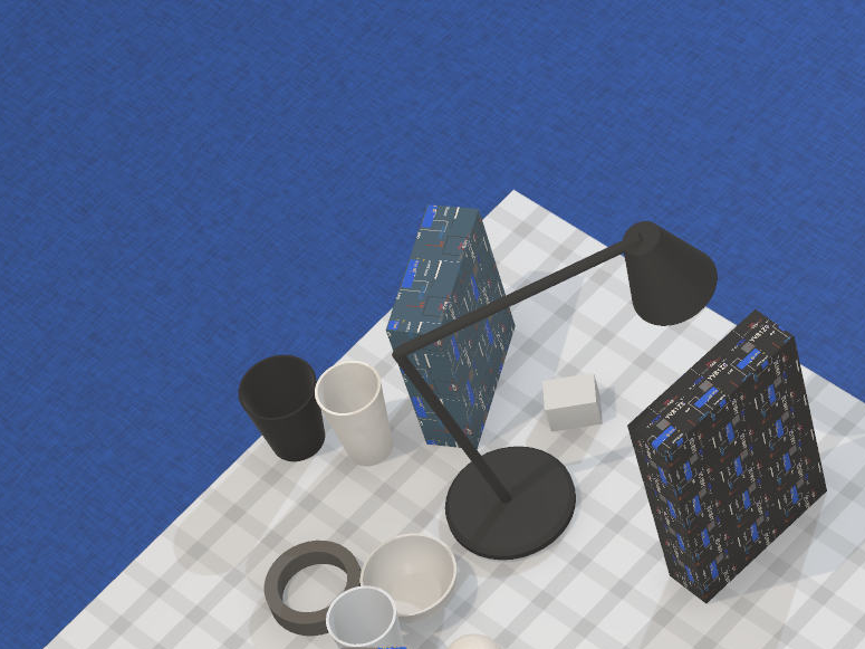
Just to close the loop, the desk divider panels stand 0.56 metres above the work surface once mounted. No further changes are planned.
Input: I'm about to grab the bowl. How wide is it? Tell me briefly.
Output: The bowl: about 0.09 metres.
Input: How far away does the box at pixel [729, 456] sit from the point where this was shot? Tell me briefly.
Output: About 3.75 metres from the camera.
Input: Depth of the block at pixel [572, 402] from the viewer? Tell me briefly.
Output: Approximately 4.01 metres.
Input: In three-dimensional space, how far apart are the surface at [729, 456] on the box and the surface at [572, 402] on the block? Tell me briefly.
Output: That's roughly 0.31 metres.
